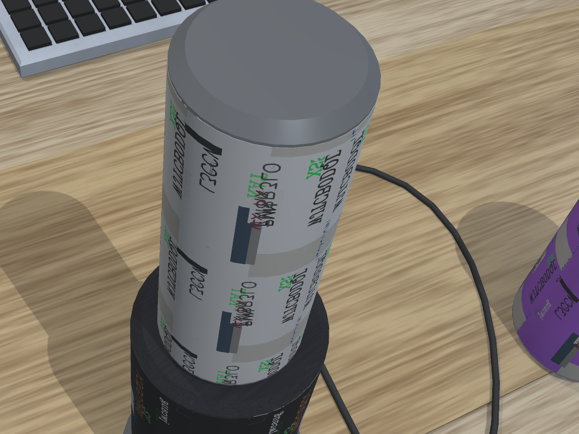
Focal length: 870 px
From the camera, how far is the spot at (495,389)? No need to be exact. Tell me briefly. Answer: Roughly 48 centimeters.
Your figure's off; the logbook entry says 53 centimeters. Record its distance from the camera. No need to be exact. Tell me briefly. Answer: That's 53 centimeters.
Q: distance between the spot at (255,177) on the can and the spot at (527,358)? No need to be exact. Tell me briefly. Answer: It comes to 37 centimeters.
